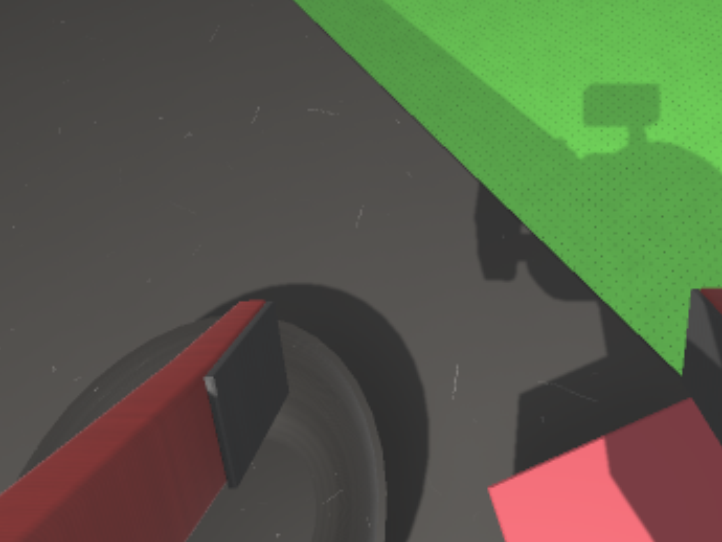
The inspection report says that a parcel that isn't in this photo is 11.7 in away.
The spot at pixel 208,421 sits 3 in from the camera.
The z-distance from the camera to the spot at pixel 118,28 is 19.3 in.
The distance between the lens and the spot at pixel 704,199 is 40.4 in.
